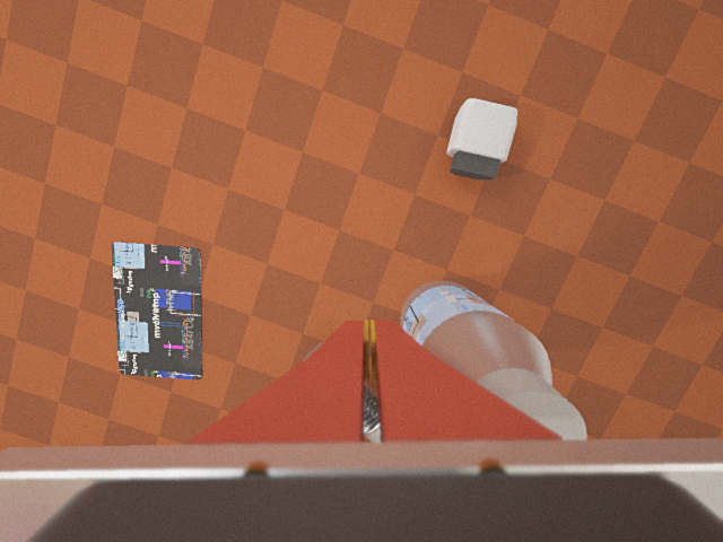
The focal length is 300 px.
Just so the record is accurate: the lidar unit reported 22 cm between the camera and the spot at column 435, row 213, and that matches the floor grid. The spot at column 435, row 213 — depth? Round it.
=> Using the given value, 22 cm.
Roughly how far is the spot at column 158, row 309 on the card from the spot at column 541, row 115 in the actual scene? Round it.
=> Straight line: 31 cm.
